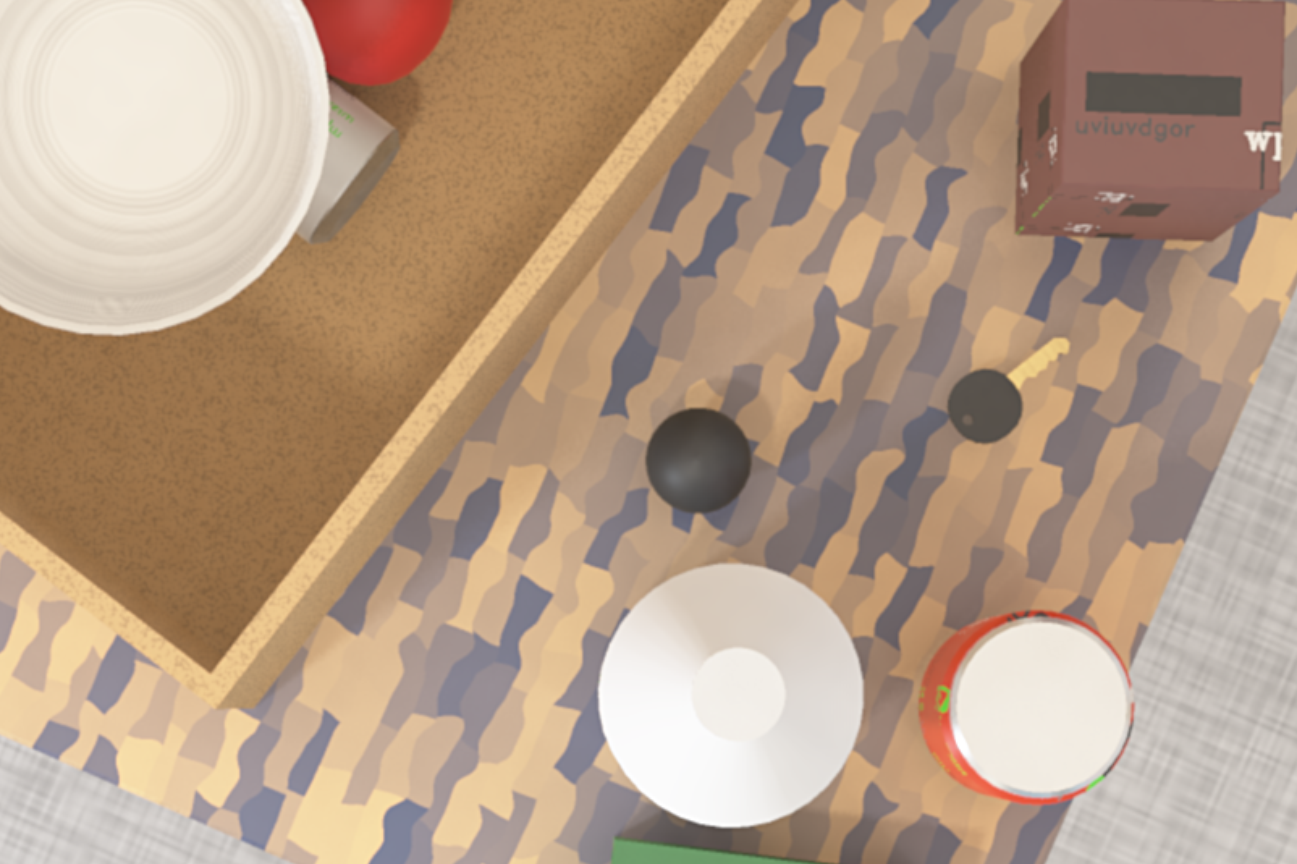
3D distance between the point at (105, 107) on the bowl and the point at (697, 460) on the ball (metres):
0.26
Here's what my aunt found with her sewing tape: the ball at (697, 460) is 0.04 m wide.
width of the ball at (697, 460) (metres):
0.04
